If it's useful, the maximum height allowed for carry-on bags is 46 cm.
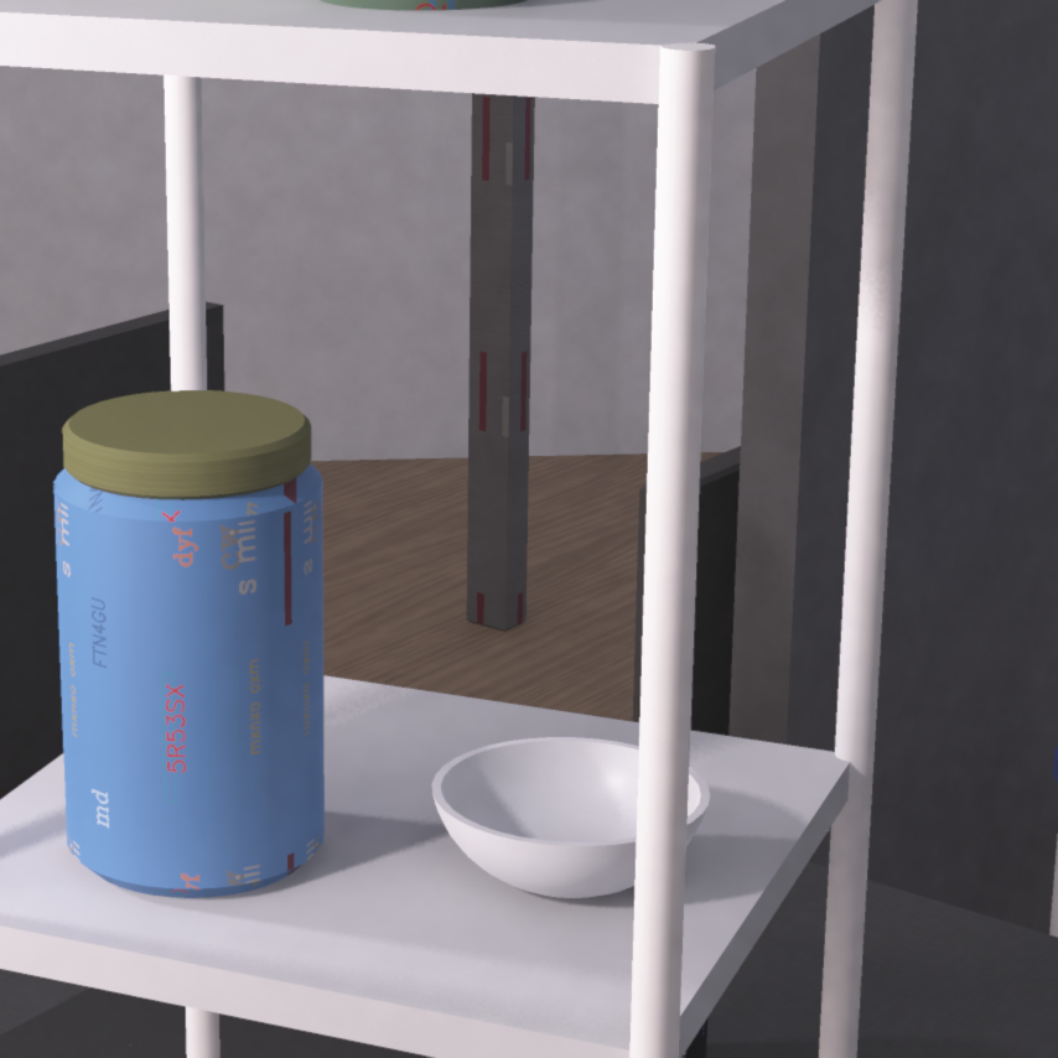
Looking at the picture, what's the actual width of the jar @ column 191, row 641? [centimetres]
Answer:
8.4
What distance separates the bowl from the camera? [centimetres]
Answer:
95.6
